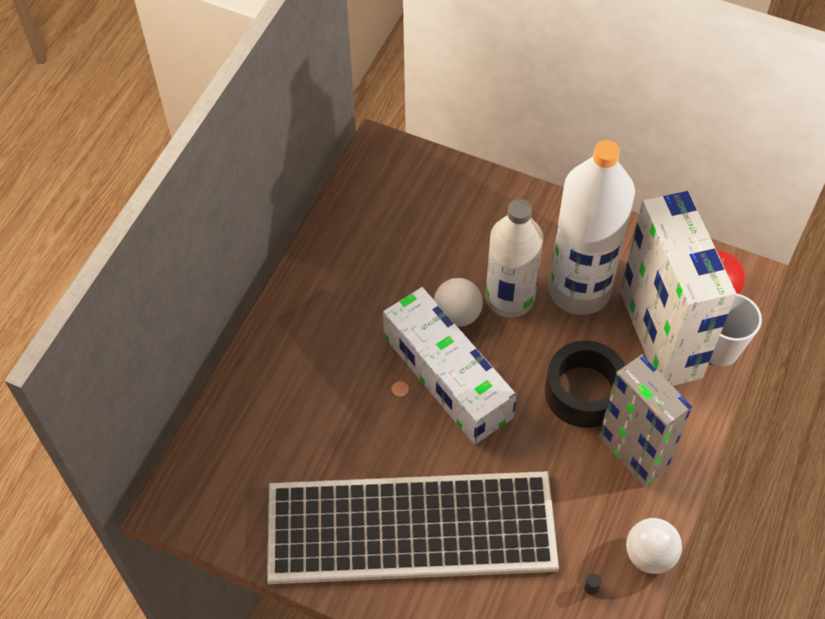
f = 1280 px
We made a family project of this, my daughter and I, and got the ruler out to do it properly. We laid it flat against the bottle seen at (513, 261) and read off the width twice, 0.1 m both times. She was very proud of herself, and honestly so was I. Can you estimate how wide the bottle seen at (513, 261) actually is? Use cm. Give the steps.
Actual span ≈ 10.0 cm, as given
Answer: 10.0 cm
